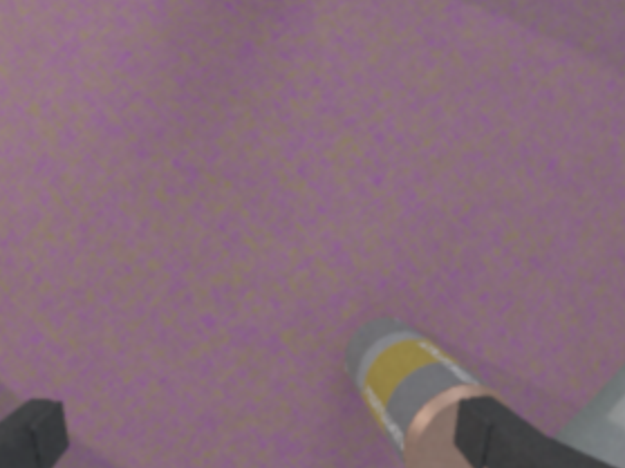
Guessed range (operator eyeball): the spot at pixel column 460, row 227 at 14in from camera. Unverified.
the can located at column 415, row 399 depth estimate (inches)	7.7
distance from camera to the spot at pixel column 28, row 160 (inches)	10.9
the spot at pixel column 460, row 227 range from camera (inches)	12.6
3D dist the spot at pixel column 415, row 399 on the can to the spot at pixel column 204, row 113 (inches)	8.2
